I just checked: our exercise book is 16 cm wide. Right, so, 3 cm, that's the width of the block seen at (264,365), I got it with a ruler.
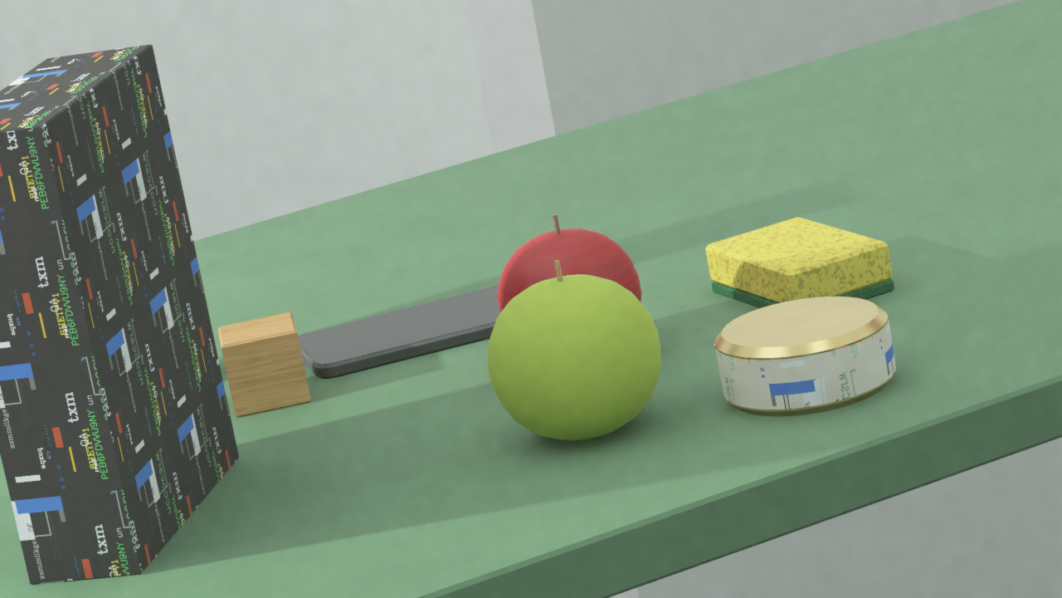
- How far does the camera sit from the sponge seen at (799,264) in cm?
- That's 138 cm.
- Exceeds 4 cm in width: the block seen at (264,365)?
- no
